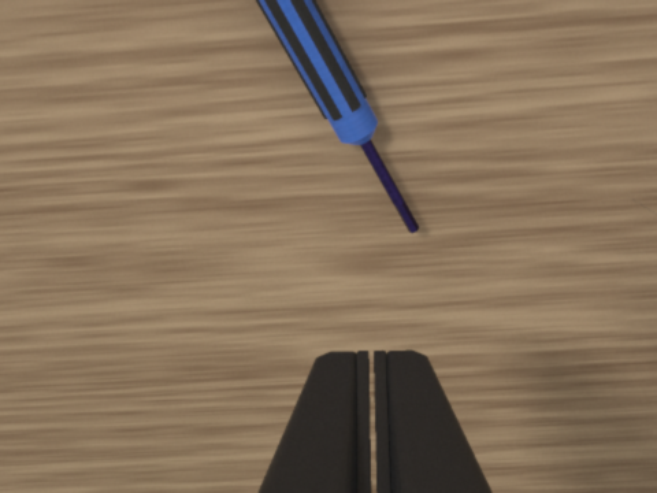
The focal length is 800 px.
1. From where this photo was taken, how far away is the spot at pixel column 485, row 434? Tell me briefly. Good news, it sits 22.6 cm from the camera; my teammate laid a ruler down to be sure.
It's 22.6 cm, as stated.
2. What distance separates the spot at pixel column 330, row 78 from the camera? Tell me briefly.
15.8 cm.
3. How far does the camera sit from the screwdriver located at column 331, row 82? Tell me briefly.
The camera is 15.8 cm from the screwdriver located at column 331, row 82.
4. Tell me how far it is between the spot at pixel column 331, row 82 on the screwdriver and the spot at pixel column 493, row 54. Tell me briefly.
Straight line: 3.4 cm.
